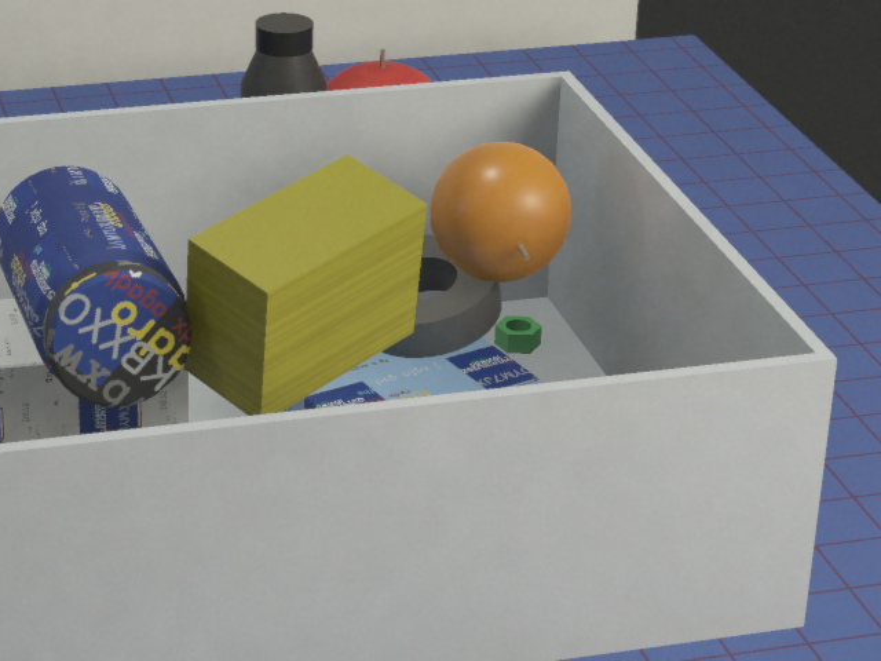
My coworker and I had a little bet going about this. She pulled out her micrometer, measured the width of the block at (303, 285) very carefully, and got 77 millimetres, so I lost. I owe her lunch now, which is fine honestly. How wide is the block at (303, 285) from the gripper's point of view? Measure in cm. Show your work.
Real size ≈ 7.7 cm (given)
So the width is 7.7 cm.
